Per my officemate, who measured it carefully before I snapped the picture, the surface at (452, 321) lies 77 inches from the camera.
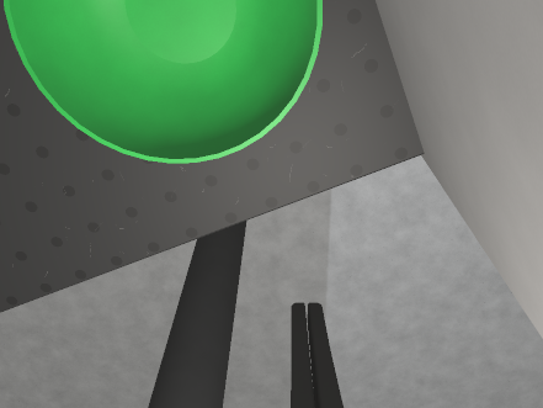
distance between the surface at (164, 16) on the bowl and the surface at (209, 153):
4.9 inches
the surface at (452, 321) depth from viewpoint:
77 inches
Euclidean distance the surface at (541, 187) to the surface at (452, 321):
76.2 inches
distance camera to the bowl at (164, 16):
16.6 inches
